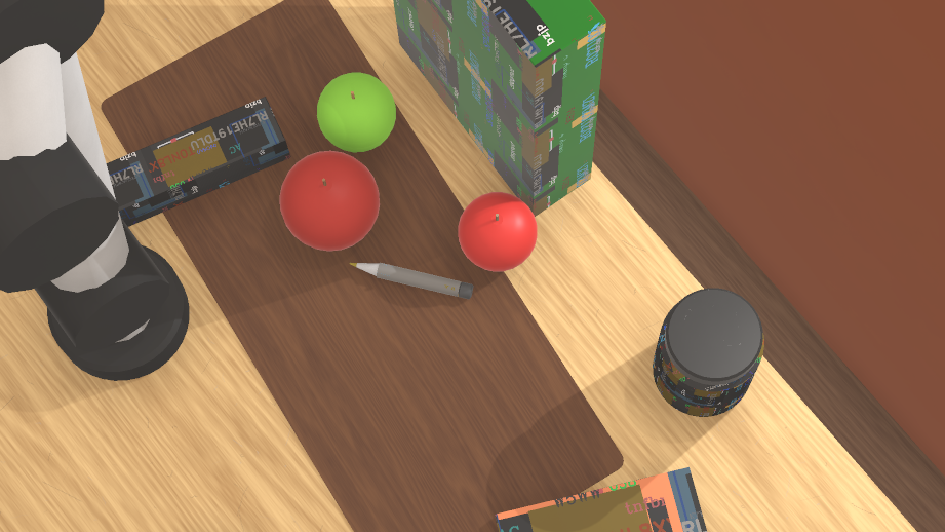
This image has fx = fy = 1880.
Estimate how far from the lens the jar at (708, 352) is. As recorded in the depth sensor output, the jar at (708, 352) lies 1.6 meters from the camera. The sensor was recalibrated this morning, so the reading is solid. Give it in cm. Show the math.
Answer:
Depth = 160.0 cm (as stated)
So the depth is 160.0 cm.
